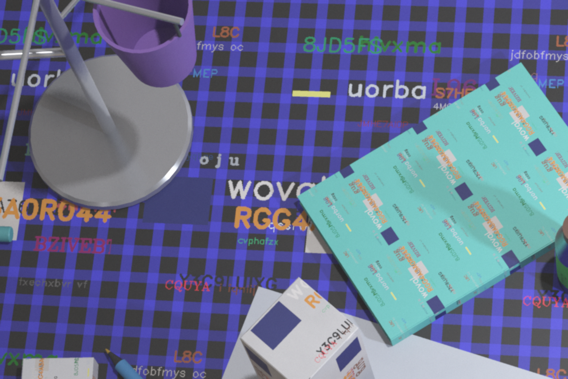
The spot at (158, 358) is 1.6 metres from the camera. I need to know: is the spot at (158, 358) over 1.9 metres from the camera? nope
